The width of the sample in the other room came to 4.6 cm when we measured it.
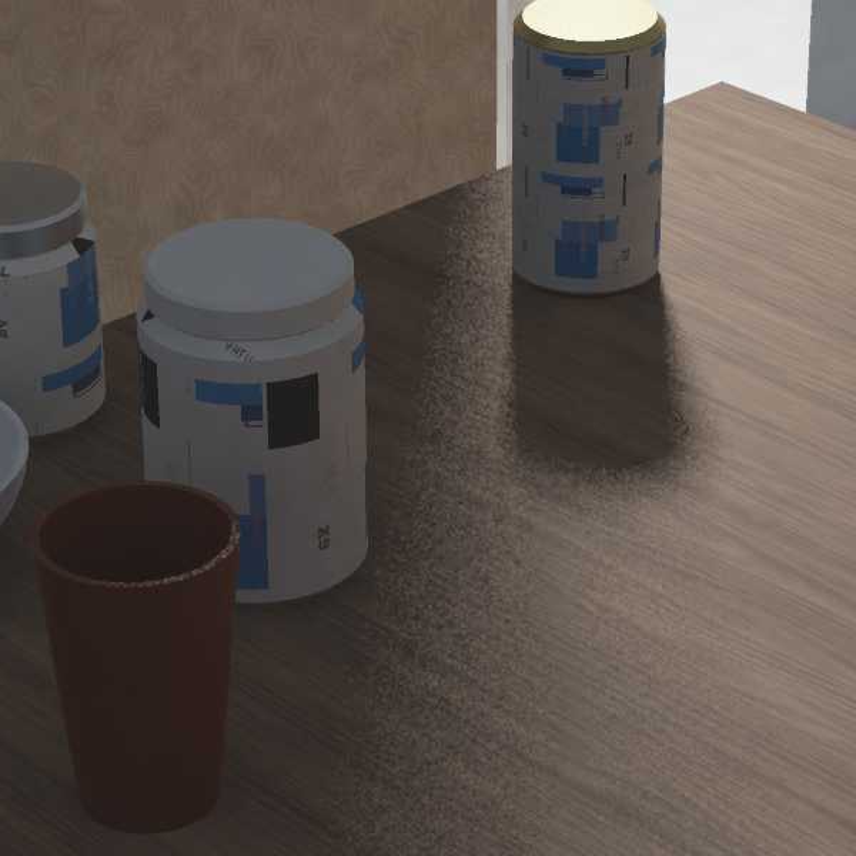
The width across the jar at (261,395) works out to 8 cm.
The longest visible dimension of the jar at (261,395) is 14 cm.
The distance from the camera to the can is 142 cm.
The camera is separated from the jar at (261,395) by 119 cm.
